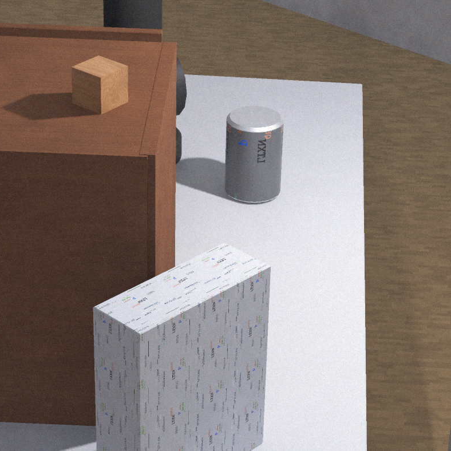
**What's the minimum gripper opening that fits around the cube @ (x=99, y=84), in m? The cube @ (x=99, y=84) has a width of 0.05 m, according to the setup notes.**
0.05 m

